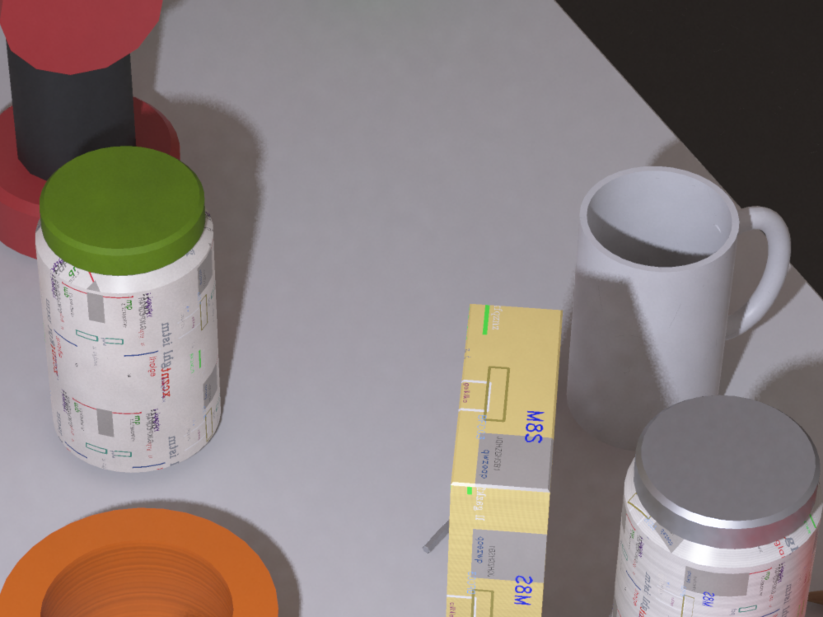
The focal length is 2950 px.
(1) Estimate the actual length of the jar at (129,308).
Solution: I'd put the jar at (129,308) at 0.5 feet.
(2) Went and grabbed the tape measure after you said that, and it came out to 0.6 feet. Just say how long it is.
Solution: 0.6 feet, going by the figure you gave.
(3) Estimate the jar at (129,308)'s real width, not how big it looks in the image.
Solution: 0.3 feet wide.
